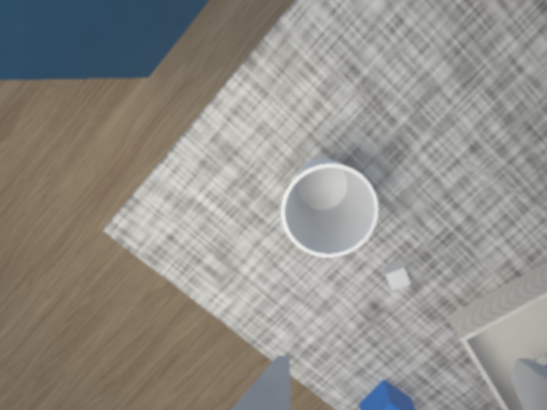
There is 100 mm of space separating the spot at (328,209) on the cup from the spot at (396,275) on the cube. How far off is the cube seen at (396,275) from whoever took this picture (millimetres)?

About 468 mm

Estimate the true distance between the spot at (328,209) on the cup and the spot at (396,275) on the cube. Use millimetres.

100 mm

